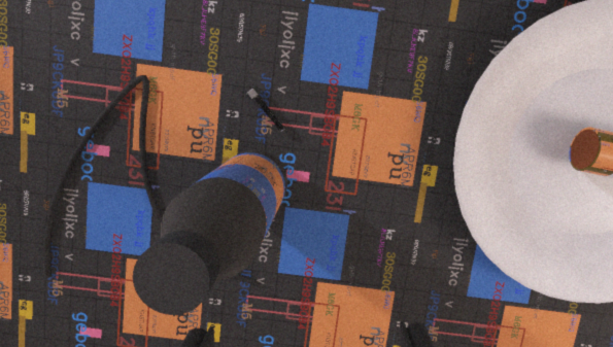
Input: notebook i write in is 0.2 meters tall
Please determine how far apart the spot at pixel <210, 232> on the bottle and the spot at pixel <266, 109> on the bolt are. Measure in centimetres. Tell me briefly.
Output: Looks like 13.8 centimeters.
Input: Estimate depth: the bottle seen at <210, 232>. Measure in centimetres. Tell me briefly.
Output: Estimated at 17.3 centimeters.
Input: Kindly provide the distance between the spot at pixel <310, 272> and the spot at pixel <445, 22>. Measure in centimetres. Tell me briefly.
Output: It's about 22.5 centimeters.
